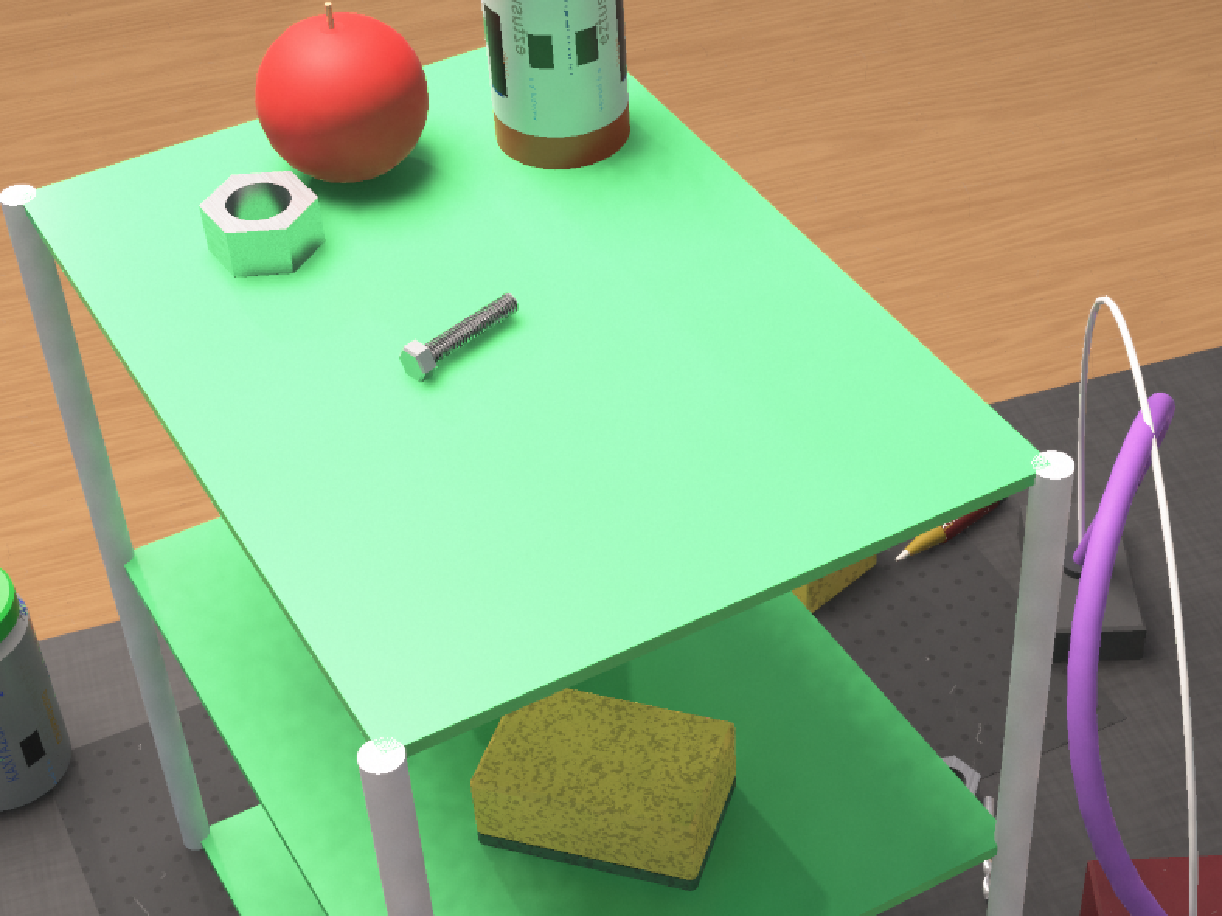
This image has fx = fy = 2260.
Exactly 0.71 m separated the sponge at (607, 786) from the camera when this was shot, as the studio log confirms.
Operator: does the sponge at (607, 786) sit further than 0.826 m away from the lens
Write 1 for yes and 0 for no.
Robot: 0
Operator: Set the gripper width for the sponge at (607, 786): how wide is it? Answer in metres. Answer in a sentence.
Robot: In reality, the sponge at (607, 786) is 0.055 m wide.
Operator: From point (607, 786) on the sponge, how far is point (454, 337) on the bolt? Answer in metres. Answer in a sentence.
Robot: Going straight from point (607, 786) on the sponge to point (454, 337) on the bolt covers 0.152 m.
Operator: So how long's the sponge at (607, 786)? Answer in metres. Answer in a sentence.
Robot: The longest visible dimension of the sponge at (607, 786) is 0.079 m.
